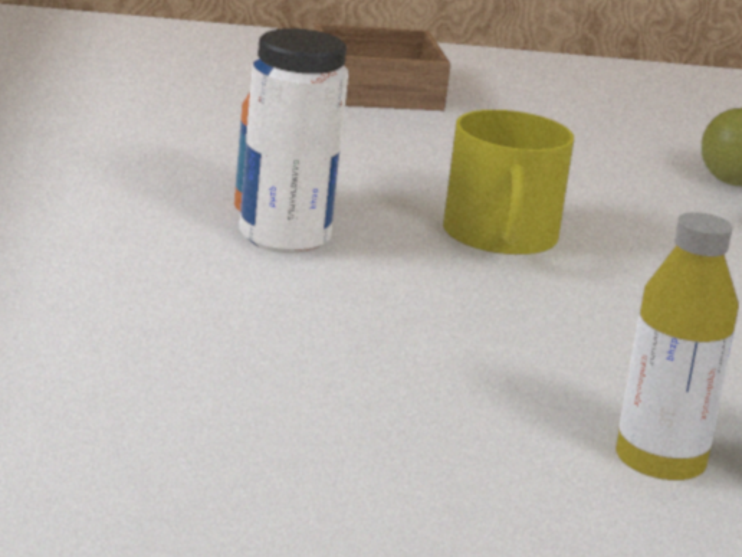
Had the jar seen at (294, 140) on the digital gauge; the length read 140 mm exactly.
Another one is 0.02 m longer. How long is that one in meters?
0.16 m
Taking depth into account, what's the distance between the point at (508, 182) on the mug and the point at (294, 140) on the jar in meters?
about 0.146 m
